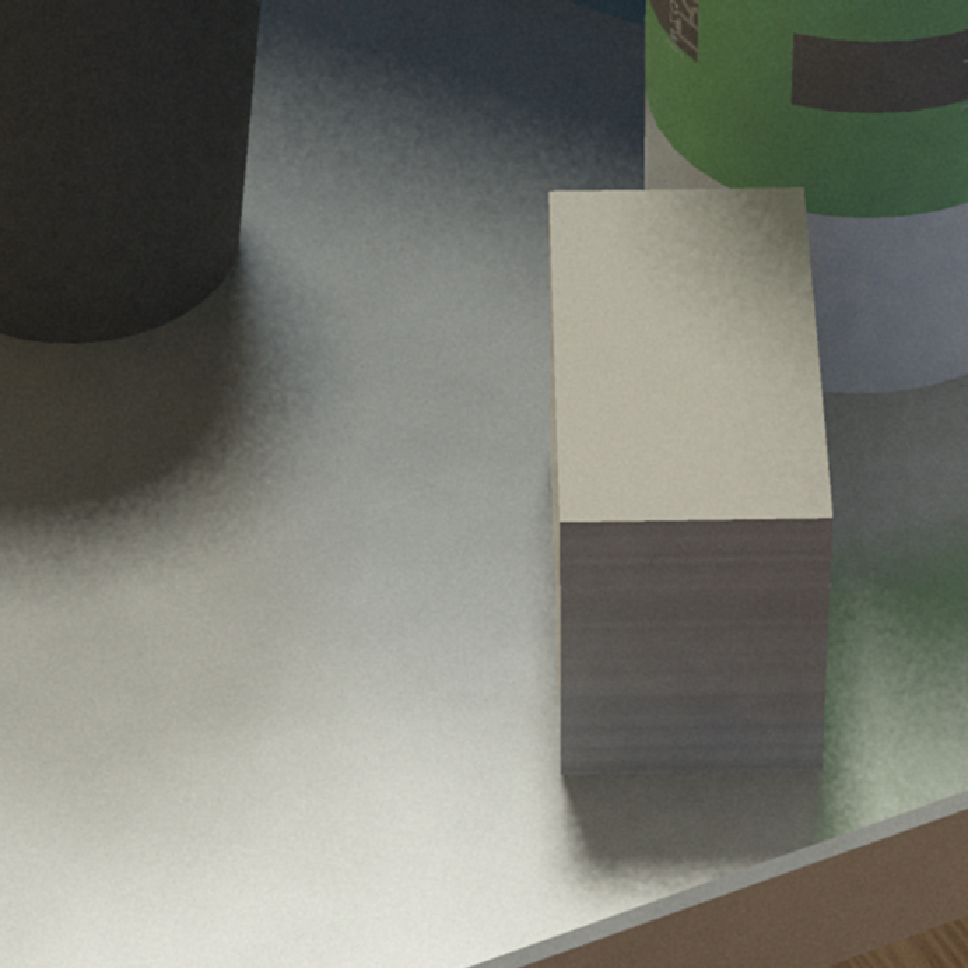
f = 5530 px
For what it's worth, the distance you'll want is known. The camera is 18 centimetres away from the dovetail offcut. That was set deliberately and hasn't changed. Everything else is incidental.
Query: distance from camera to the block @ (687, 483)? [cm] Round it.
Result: about 88 centimetres
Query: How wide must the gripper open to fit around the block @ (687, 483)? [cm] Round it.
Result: about 4 centimetres
